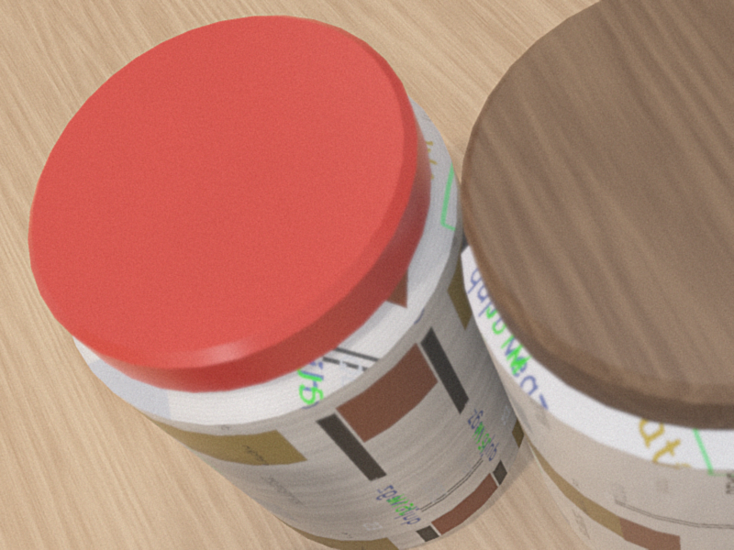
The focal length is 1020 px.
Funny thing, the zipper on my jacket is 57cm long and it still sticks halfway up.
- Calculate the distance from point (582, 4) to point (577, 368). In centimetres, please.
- I'd say 22 cm.
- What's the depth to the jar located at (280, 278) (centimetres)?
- About 16.9 cm.
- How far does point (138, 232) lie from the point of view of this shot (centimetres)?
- 18.2 cm from the camera.
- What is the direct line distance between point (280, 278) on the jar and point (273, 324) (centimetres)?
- Just about 0.8 cm.
